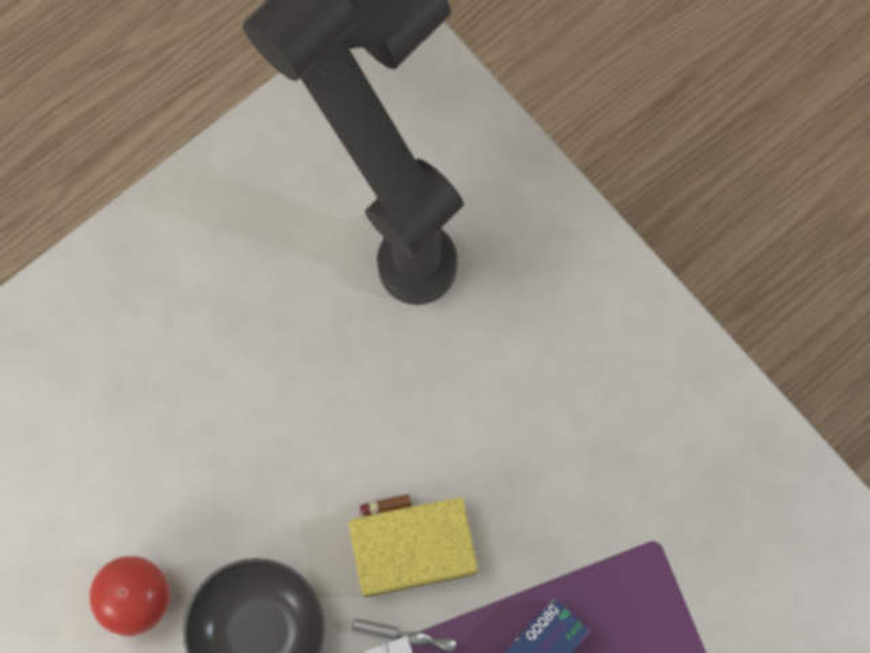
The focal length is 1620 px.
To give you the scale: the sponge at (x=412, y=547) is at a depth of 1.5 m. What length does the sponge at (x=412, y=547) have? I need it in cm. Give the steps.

Depth = 150.0 cm (your figure)
Edges: (354, 559), (469, 535)
Span in the image = sqrt((469 - 354)^2 + (559 - 535)^2) = 117 px
Physical span = depth * span in the image / focal length = 150.0 * 117 / 1620 = 10.8 cm
